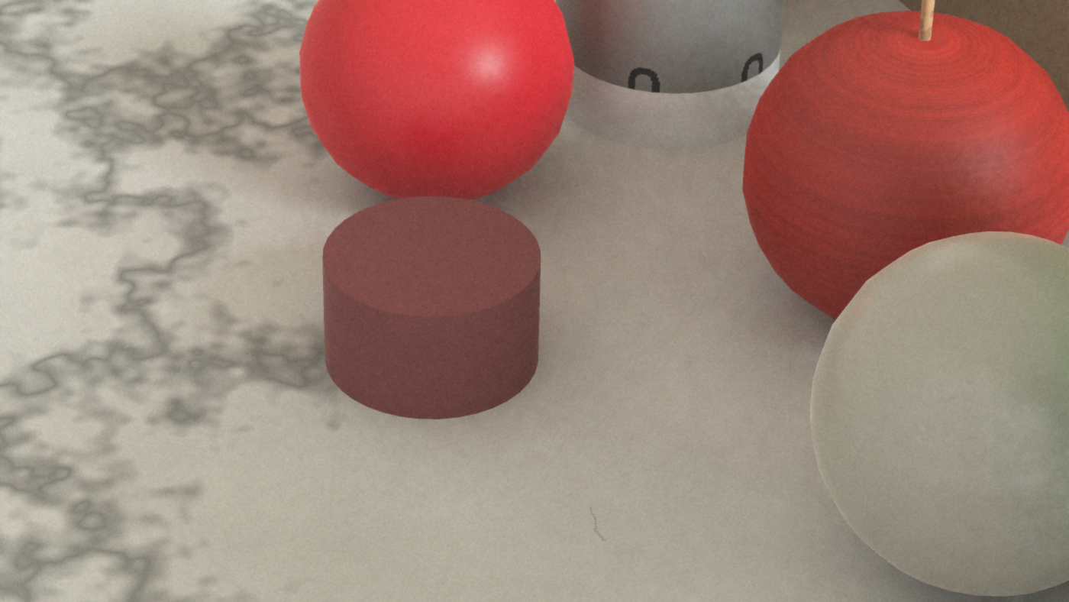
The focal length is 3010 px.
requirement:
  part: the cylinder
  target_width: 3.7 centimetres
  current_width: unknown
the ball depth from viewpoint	52.2 centimetres
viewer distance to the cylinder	59.3 centimetres
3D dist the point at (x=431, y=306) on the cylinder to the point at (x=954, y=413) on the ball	11.9 centimetres
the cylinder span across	4.3 centimetres
